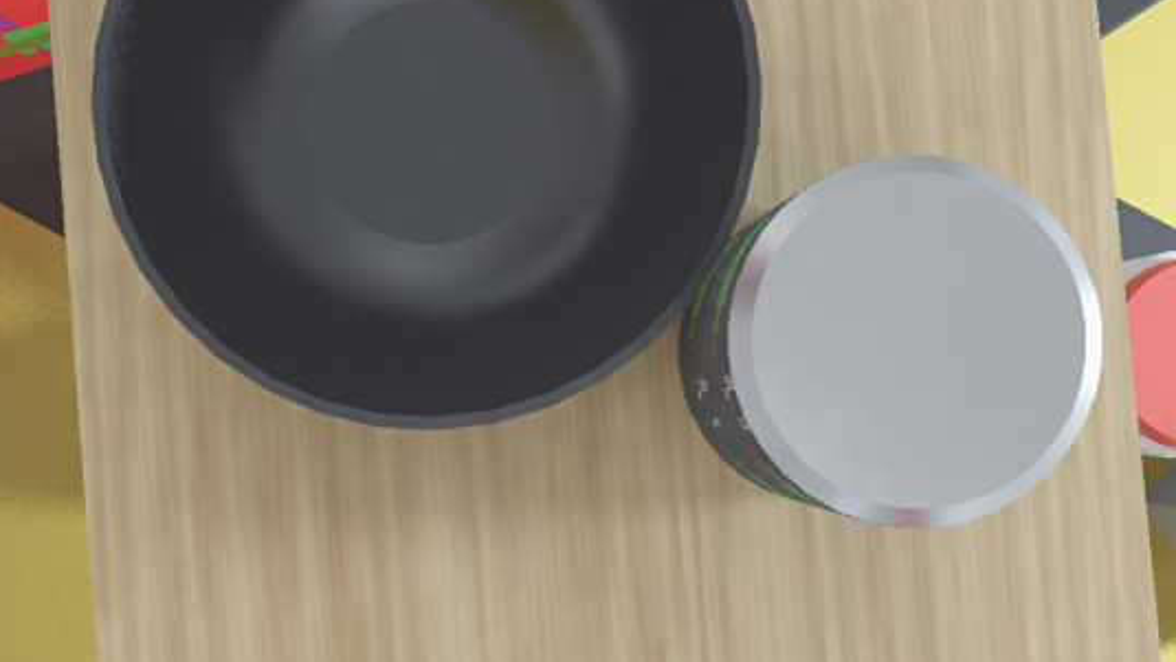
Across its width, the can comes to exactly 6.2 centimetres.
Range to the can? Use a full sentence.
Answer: The z-distance from the camera to the can is 30.3 centimetres.
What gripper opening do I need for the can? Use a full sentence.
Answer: The can has a width of 6.2 centimetres.
